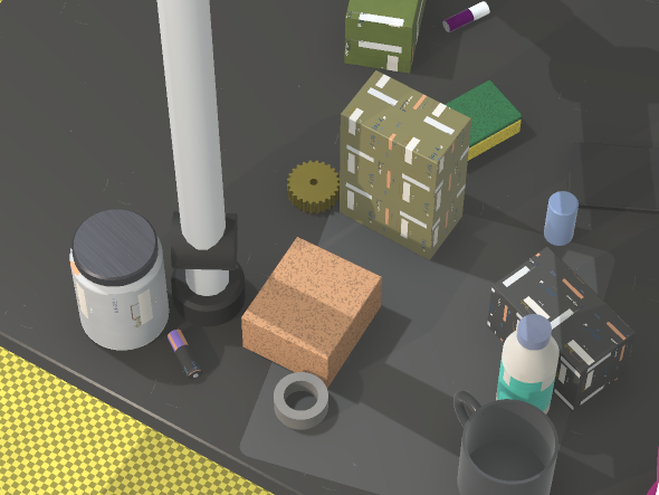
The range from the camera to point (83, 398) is 2.72 m.
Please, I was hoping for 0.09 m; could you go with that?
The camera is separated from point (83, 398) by 2.72 m.
